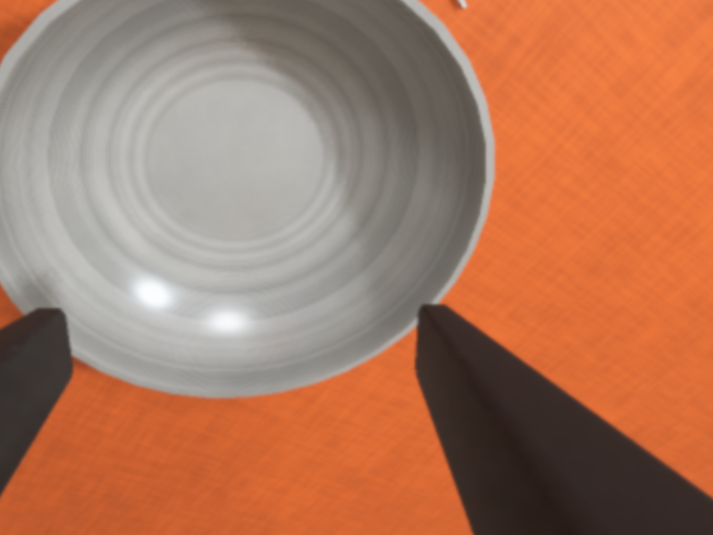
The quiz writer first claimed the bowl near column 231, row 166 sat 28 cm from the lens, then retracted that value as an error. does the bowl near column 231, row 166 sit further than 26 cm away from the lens no
